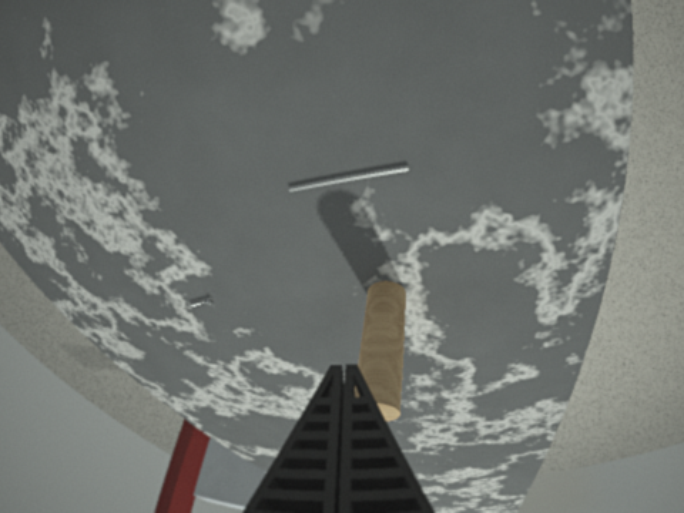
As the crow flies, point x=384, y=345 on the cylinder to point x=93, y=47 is 220 mm.
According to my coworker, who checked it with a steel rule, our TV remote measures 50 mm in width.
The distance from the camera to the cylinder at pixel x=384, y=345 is 195 mm.
